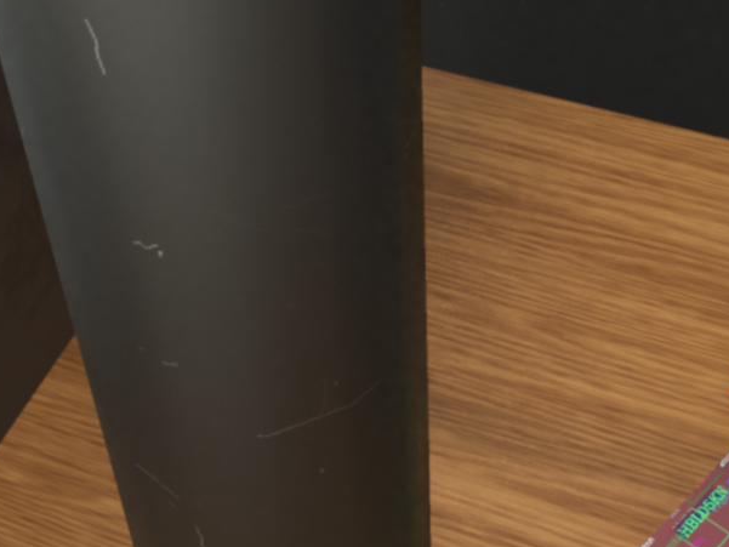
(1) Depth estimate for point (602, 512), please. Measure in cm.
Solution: 76.3 cm.
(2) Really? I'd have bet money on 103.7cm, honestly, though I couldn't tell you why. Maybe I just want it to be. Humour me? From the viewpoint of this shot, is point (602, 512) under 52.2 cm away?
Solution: Nope.
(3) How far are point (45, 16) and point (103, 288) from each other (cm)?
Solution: 7.2 cm.
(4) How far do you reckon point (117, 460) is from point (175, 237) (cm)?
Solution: 10.7 cm.
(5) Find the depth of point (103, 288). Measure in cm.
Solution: 31.7 cm.
